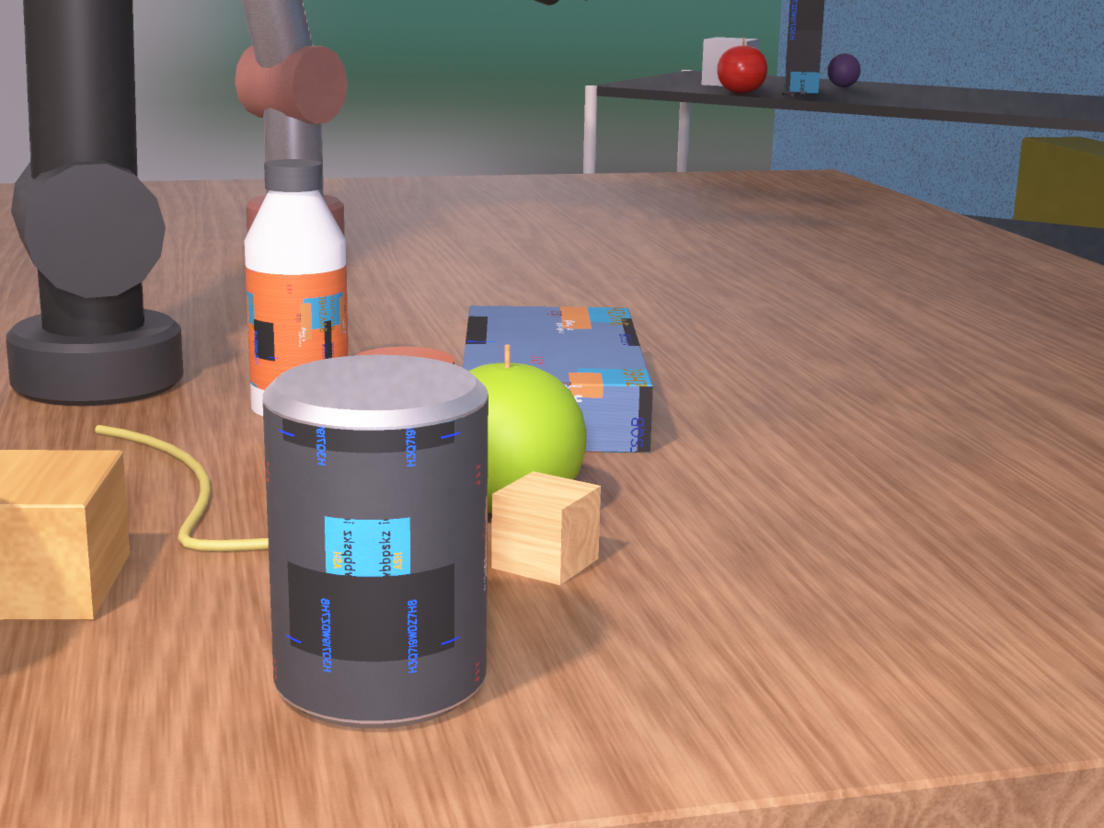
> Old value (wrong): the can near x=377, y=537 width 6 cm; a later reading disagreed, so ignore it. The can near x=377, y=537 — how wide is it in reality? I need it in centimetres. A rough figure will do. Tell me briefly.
Maybe 7 cm.
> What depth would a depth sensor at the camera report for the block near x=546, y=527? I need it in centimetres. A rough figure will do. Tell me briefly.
Looks like 61 cm.
